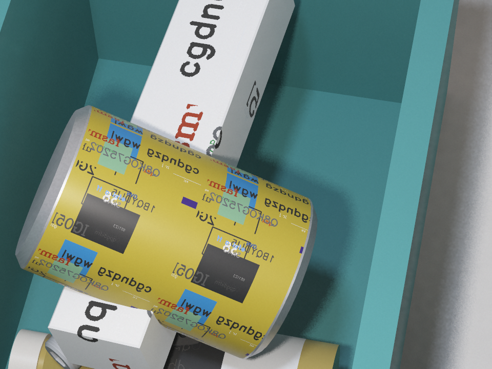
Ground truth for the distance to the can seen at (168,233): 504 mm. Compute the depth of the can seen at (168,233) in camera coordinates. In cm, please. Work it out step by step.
Depth = 50.4 cm, as given
No estimate is needed, so the answer is 50.4 cm.
